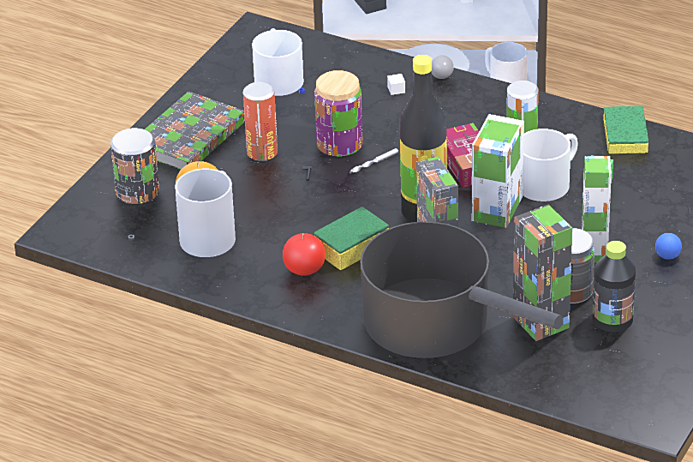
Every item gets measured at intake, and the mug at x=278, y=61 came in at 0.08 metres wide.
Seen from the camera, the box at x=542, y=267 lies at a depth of 3.68 metres.
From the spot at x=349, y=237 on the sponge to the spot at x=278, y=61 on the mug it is 0.45 metres.
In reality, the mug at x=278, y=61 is 0.08 metres wide.
